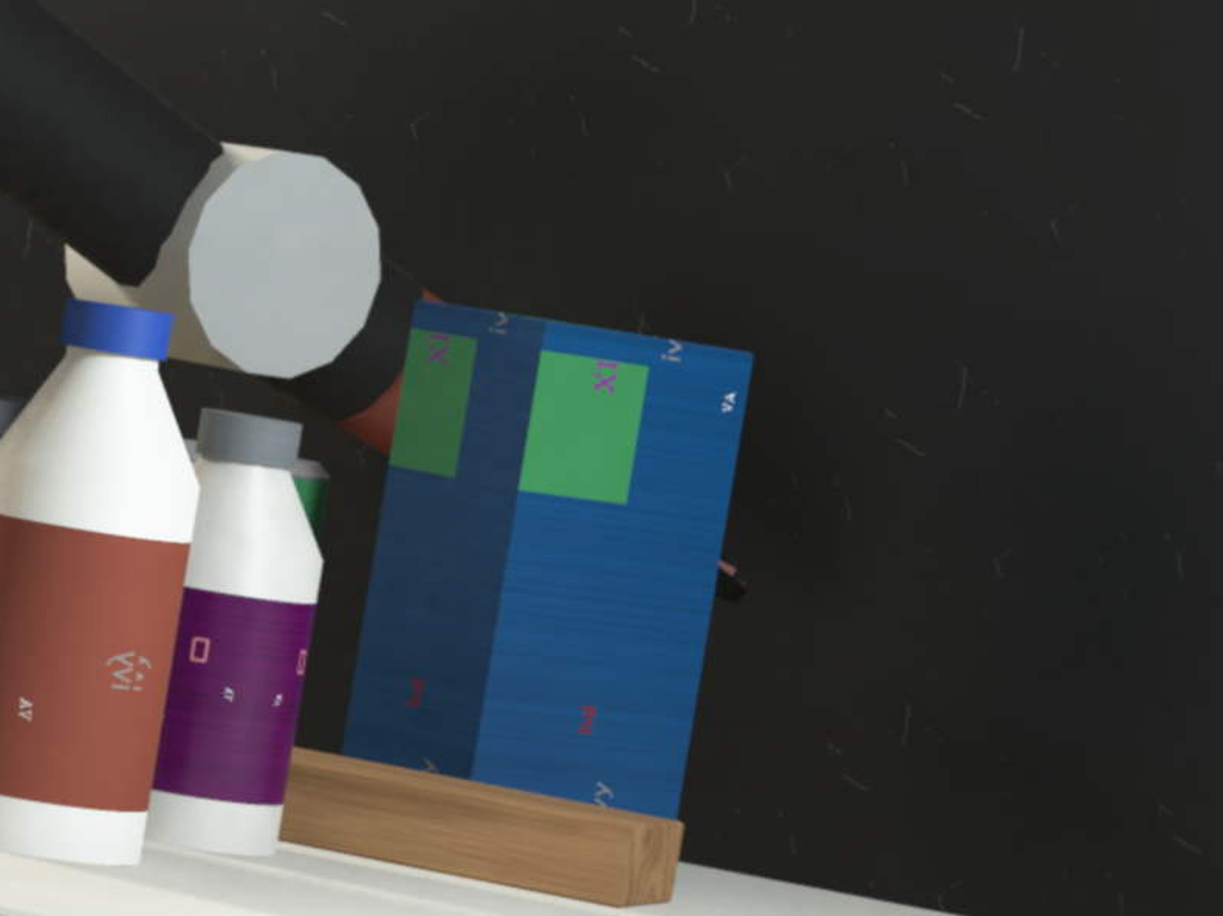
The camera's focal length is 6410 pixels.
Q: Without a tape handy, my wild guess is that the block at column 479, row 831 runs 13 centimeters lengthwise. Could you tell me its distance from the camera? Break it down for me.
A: Real size: about 12.0 cm
Edges: (285, 794), (676, 870)
Size in the image = sqrt((676 - 285)^2 + (870 - 794)^2) = 398 px
Distance = focal length * real size / size in the image = 6410 * 12.0 / 398 = 193.3 cm
